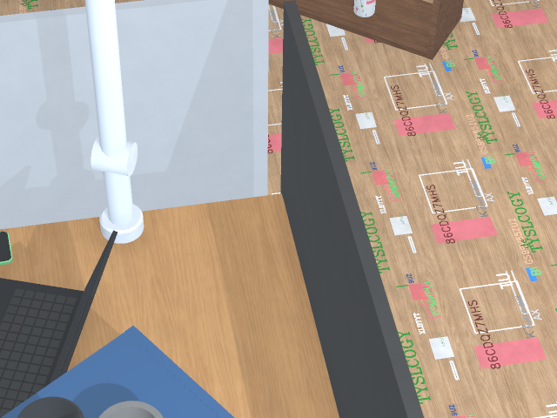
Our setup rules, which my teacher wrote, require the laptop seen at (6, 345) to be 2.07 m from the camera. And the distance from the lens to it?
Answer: 2.31 m.
